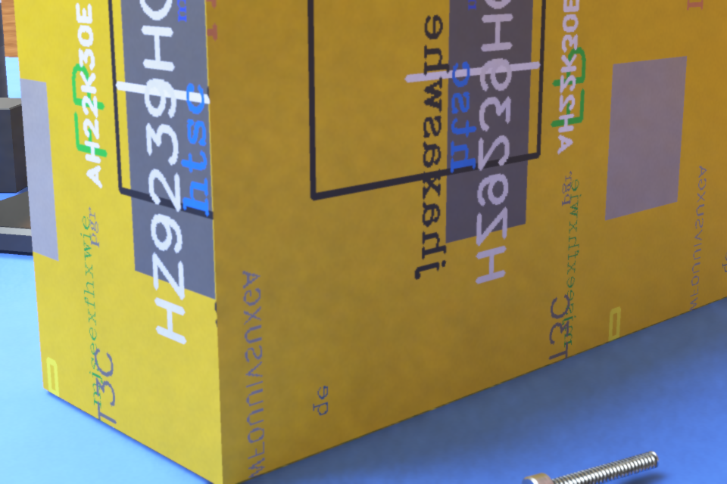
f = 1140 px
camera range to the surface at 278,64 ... 18 cm
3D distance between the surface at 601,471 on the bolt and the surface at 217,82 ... 9 cm
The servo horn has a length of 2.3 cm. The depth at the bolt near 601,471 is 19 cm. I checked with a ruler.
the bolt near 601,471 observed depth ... 19 cm
